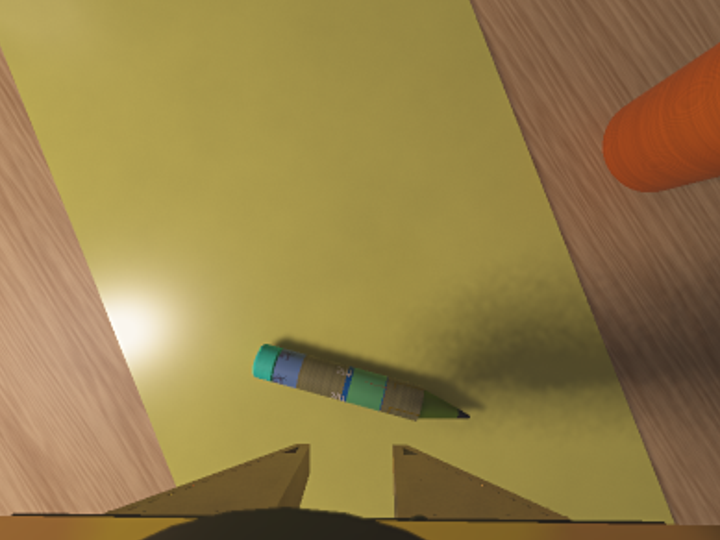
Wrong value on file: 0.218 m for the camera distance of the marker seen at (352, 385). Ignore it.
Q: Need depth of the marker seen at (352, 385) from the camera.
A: Maybe 0.171 m.
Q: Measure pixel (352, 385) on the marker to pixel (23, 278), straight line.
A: 0.162 m
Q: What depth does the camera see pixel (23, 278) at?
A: Roughly 0.199 m from the viewpoint.
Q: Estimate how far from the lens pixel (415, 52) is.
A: Close to 0.179 m.
